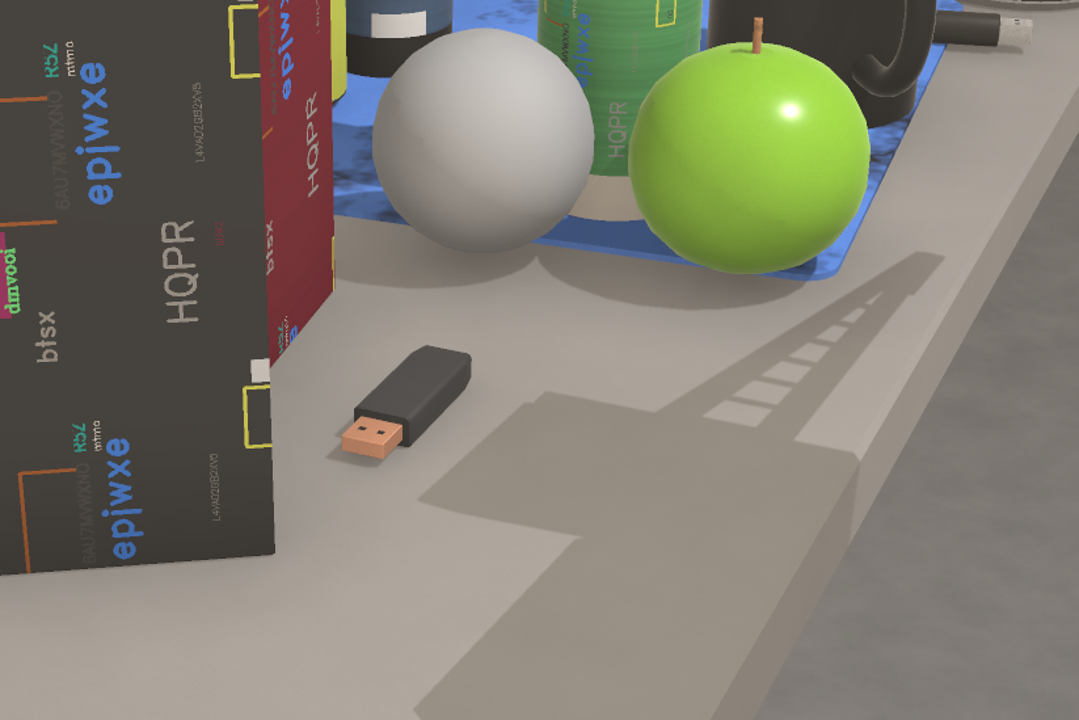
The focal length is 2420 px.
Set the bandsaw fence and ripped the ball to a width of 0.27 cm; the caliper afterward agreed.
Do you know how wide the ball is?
That 0.27 cm doesn't fit this picture. I'd estimate 6.5 cm.

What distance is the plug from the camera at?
It's roughly 89.8 cm from the lens.

